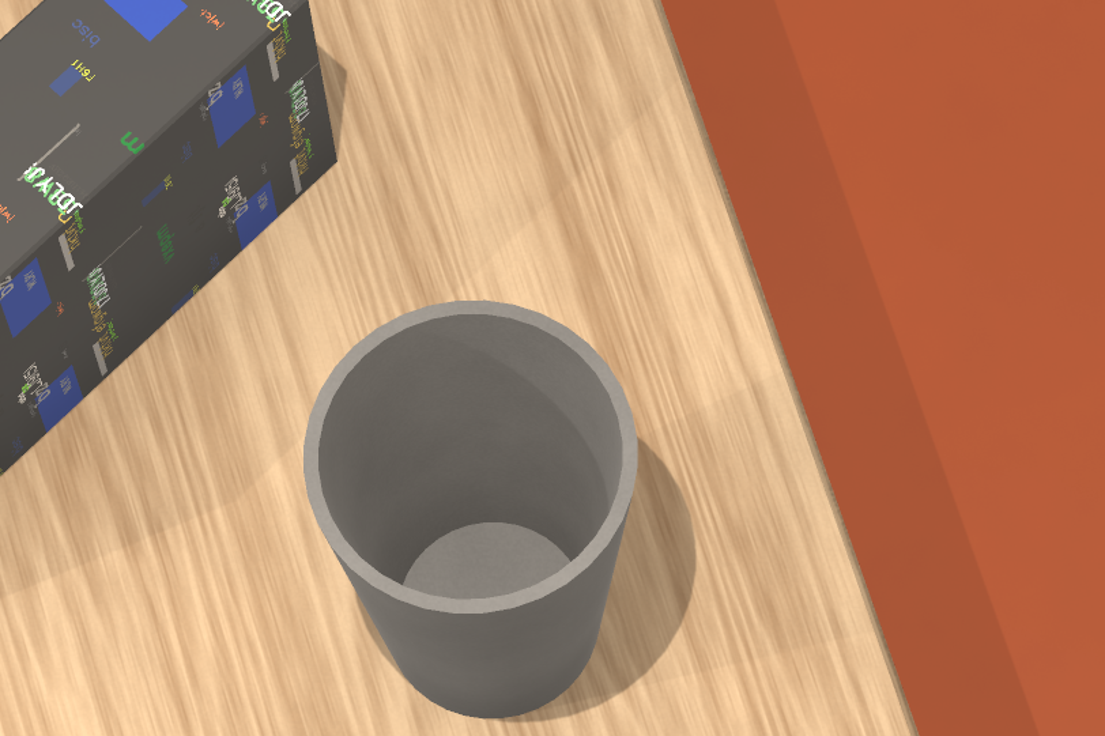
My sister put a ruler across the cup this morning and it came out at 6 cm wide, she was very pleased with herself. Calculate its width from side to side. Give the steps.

Real size = 6.0 cm (as stated)
So the width is 6.0 cm.
